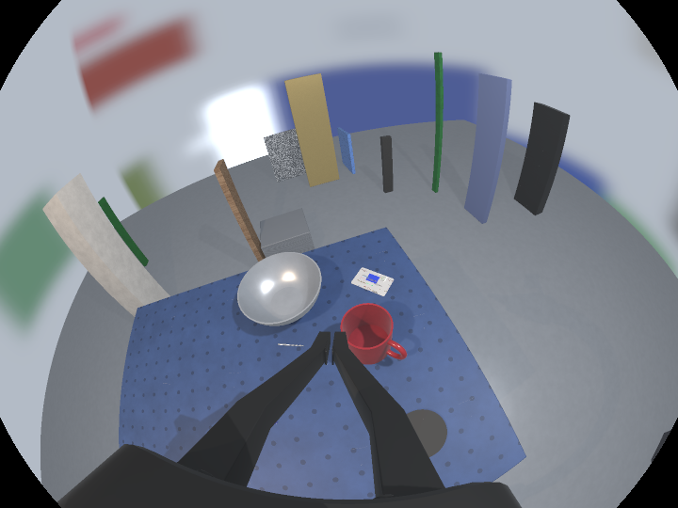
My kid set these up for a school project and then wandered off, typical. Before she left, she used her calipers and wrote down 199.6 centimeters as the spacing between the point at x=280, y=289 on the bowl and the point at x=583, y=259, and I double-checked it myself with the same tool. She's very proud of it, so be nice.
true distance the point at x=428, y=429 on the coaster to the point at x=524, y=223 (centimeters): 181.9
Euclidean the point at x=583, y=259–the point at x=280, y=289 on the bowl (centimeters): 199.6
